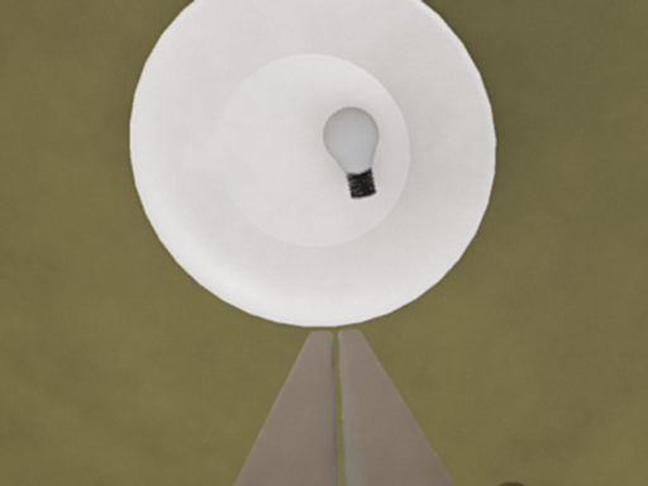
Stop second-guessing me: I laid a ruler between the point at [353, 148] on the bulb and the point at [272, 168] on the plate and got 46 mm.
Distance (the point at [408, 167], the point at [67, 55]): 157 mm
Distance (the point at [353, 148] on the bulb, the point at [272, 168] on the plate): 46 mm
